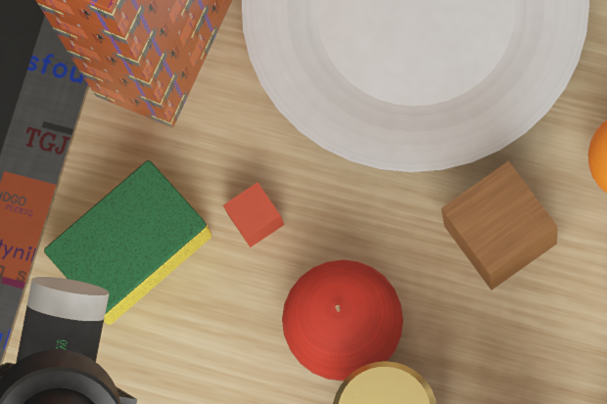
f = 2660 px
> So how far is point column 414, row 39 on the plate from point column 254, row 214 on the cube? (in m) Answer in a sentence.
I get 0.17 m.
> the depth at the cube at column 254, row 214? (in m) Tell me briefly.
Approximately 1.78 m.
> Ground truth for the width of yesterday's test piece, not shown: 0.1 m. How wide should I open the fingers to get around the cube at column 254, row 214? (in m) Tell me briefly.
Around 0.03 m across.
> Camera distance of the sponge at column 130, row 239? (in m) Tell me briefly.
Somewhere near 1.77 m.
